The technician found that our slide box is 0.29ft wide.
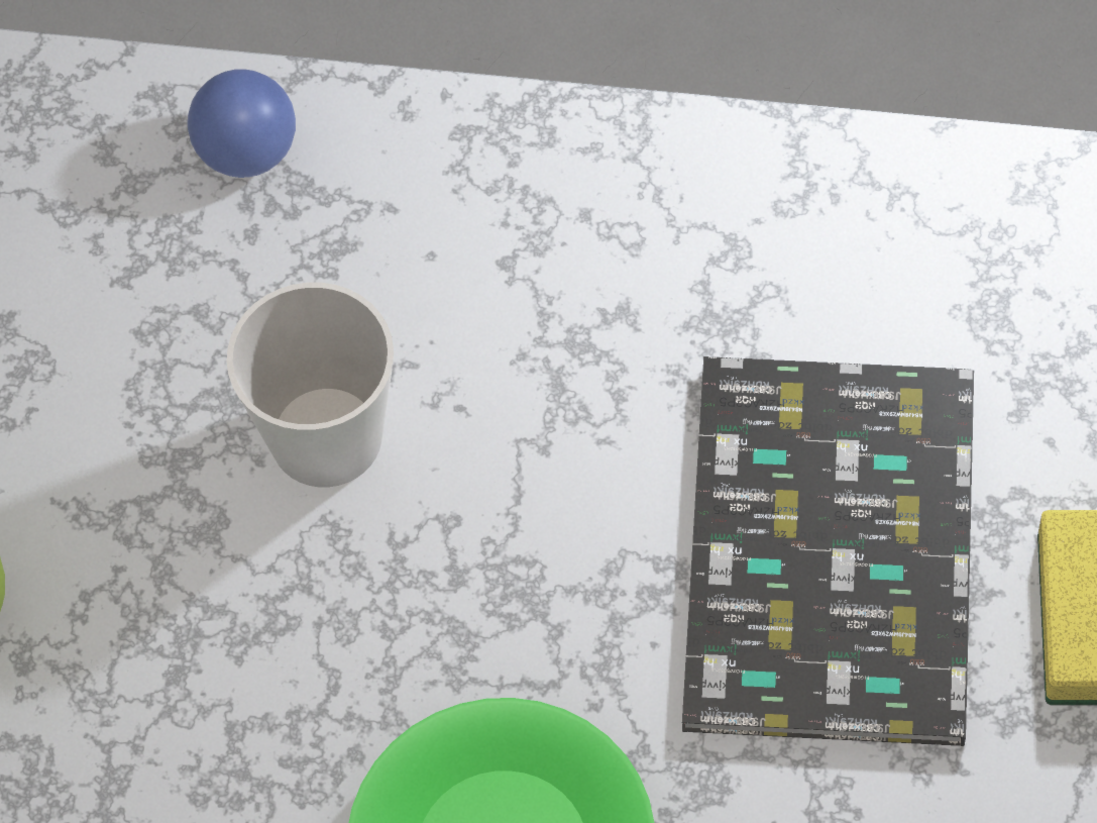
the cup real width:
0.3ft.
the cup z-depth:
6.3ft.
